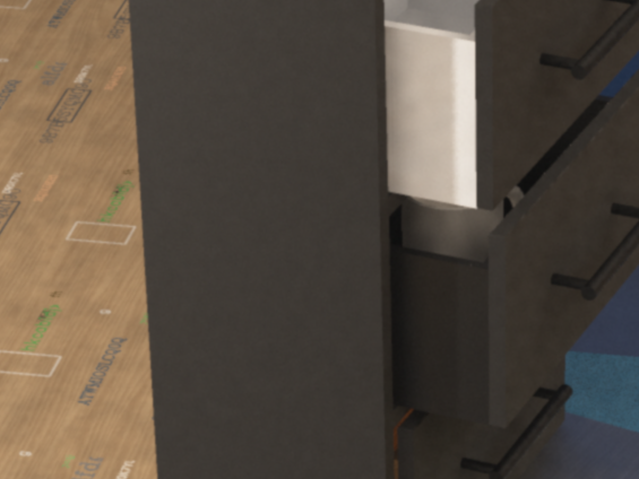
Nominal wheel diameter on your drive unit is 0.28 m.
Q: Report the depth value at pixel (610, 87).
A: 2.88 m
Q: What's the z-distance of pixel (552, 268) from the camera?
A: 2.41 m
